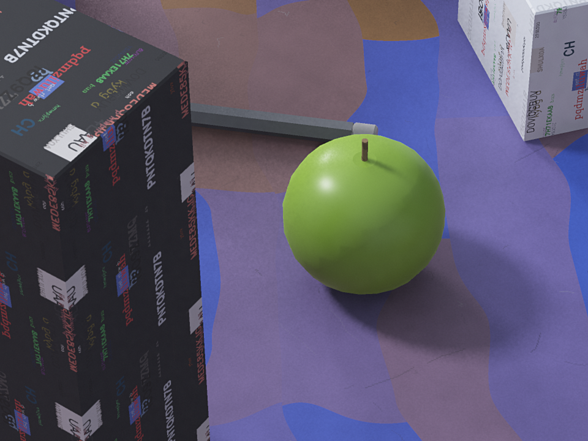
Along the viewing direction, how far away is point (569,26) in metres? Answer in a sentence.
The camera is 0.922 m from point (569,26).
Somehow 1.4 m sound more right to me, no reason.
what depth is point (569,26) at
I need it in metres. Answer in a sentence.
The camera is 0.922 m from point (569,26).
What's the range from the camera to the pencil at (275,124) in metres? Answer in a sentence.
The camera is 0.96 m from the pencil at (275,124).
